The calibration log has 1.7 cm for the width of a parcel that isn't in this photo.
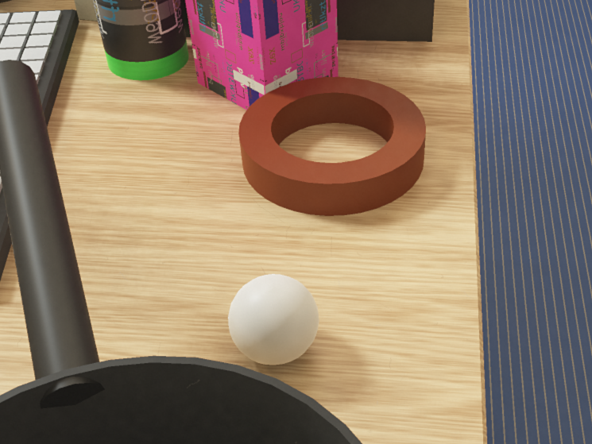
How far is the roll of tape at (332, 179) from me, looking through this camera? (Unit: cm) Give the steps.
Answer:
Physical span ≈ 11.0 cm
Endpoints: (240, 146), (424, 146)
Span in pixels = 424 − 240 = 184 px
Focal length ≈ 830 px
Depth = focal length × physical span / span in pixels = 830 × 11.0 / 184 = 49.6 cm
